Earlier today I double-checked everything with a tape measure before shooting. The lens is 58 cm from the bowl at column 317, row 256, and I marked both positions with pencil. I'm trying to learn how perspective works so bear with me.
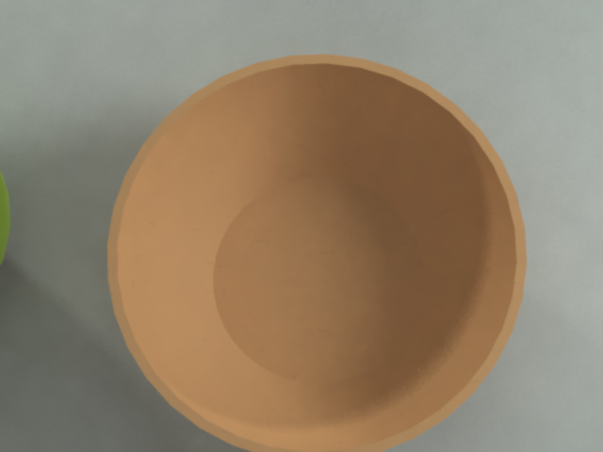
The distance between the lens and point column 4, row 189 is 55.4 cm.
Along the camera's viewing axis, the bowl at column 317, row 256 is 58 cm out.
